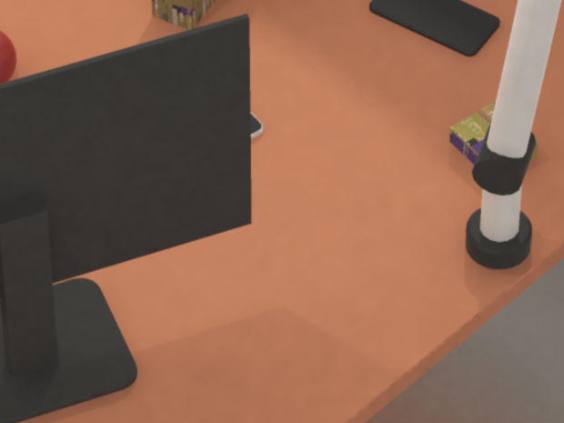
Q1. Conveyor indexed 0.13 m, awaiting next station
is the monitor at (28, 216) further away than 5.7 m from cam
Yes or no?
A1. no

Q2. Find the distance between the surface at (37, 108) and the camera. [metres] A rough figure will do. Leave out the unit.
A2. 3.9

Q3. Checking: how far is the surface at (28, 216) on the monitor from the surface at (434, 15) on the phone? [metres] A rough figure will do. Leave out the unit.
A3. 0.8

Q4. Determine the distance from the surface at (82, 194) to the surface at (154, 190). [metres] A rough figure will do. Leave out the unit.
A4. 0.1

